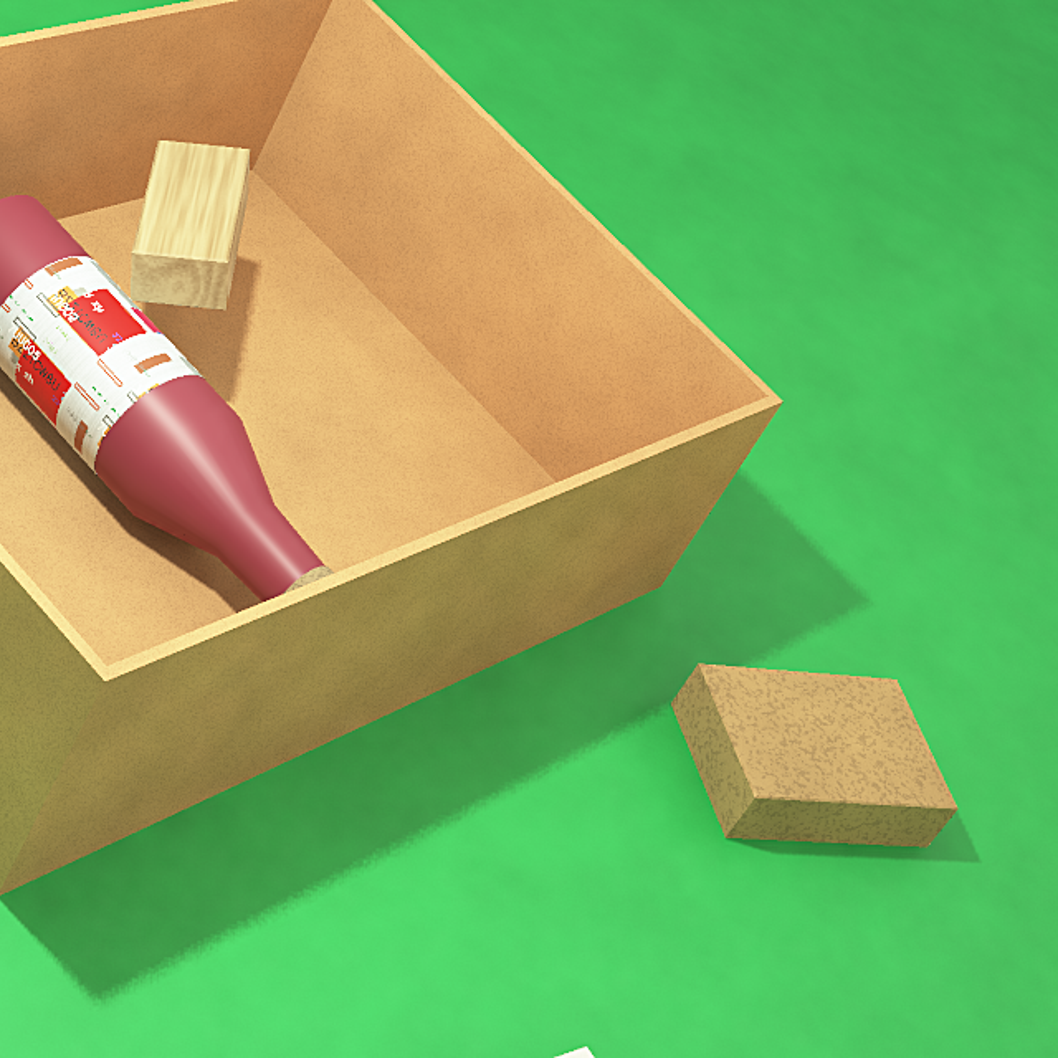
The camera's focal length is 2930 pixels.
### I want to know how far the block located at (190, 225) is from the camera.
Somewhere near 1243mm.

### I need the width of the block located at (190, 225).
I'd put it at 44mm.

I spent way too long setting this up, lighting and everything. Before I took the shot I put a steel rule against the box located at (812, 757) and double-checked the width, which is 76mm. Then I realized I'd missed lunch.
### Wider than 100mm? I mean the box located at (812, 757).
No

